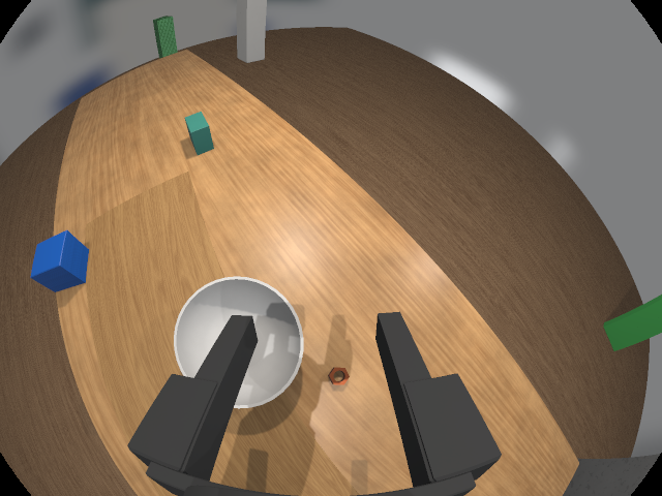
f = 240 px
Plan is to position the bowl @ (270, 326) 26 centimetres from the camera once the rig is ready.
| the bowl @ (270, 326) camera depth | 24.9 centimetres |
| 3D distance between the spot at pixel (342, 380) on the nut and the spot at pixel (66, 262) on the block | 39.2 centimetres |
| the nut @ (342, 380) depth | 22.9 centimetres |
